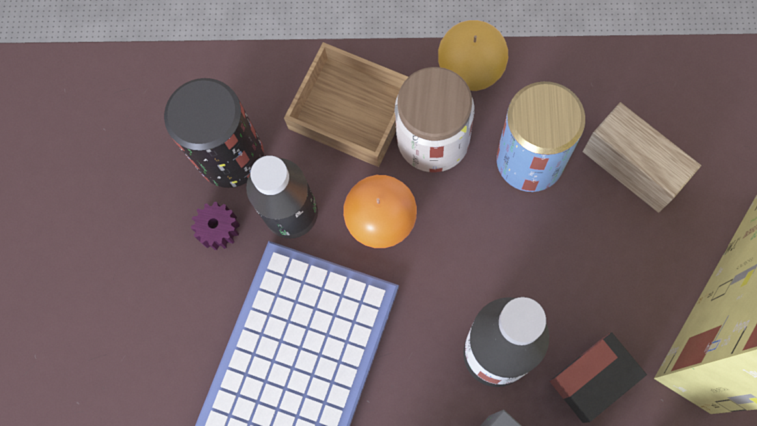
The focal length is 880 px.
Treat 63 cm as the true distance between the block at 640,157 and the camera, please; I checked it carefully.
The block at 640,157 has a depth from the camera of 63 cm.
